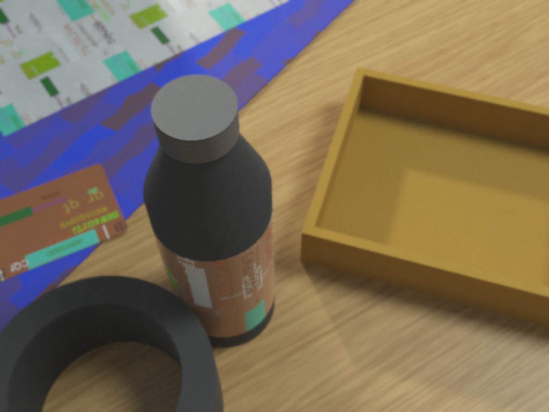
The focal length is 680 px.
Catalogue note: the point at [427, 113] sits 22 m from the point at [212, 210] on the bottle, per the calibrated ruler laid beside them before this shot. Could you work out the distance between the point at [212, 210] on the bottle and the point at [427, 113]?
I think there's been a mix-up: it looks like 21.9 cm, not 22 m.
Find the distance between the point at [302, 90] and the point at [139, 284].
19.1 cm
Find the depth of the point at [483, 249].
38.1 cm
